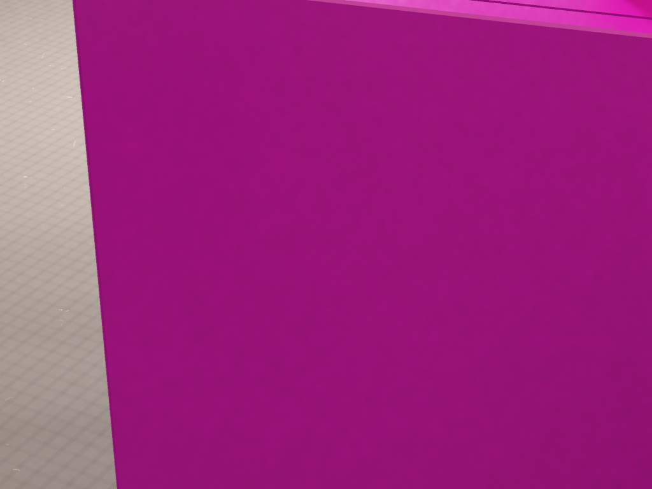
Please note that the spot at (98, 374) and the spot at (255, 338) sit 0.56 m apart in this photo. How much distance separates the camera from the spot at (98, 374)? 0.982 m
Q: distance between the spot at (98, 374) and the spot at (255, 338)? 0.56 m
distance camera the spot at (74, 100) 1.407 m
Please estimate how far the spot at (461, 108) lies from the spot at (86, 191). 0.882 m
